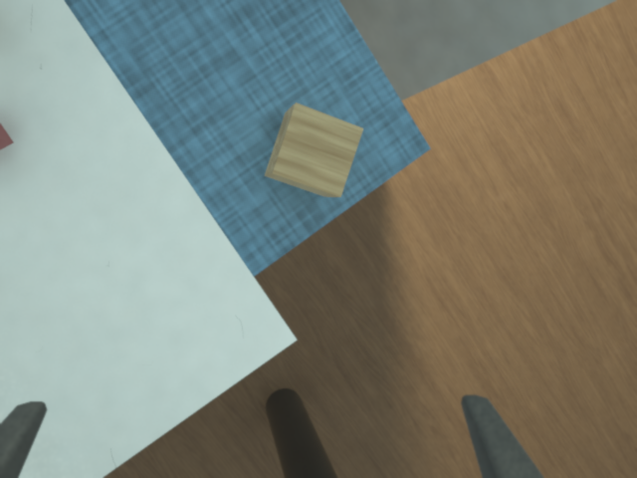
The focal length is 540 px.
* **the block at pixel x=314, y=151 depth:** 12 inches
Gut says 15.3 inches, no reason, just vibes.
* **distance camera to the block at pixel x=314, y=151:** 12 inches
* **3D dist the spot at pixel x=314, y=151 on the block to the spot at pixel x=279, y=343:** 5.1 inches
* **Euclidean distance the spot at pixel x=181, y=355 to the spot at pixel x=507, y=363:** 49.4 inches
